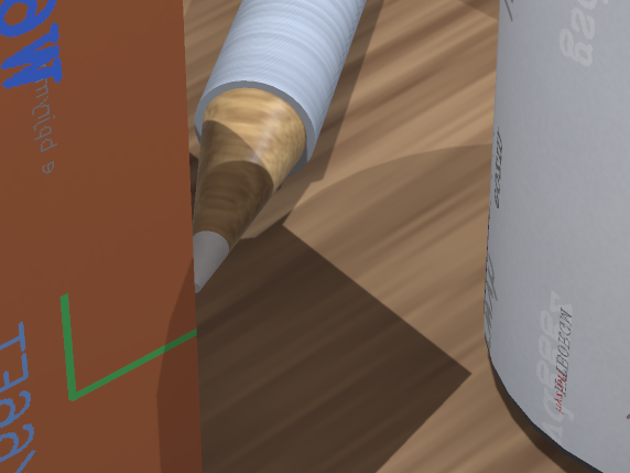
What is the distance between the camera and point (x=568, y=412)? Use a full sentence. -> The range from the camera to point (x=568, y=412) is 0.298 metres.
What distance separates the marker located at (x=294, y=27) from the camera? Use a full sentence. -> Relative to the camera, the marker located at (x=294, y=27) sits at a depth of 0.35 metres.
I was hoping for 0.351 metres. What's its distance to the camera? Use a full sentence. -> The marker located at (x=294, y=27) is at a depth of 0.35 metres.
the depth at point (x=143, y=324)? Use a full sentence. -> Relative to the camera, point (x=143, y=324) sits at a depth of 0.249 metres.
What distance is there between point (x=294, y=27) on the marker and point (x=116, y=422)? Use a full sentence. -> A string stretched from point (x=294, y=27) on the marker to point (x=116, y=422) would measure 0.109 metres.
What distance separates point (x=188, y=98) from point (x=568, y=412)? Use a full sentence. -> A straight line from point (x=188, y=98) to point (x=568, y=412) would be 0.093 metres long.
